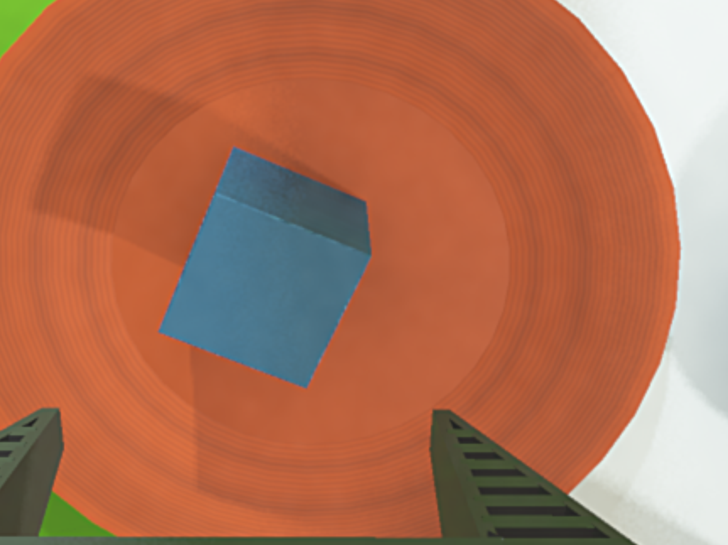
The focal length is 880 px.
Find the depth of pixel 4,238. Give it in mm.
272 mm
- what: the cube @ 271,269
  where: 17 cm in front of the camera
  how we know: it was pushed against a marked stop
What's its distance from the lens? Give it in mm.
170 mm
